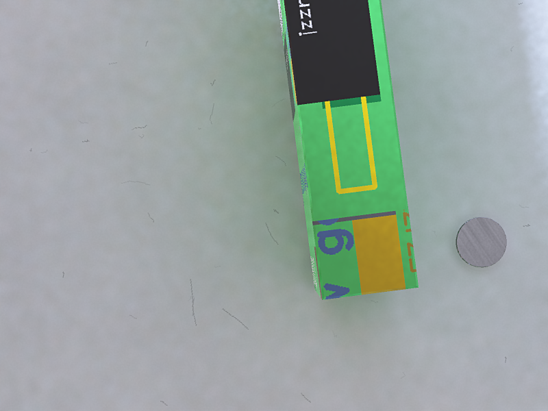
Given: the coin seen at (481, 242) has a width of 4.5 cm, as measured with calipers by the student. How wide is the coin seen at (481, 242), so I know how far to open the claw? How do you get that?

True span ≈ 4.5 cm (your figure)
There's nothing to calculate: the width is 4.5 cm.
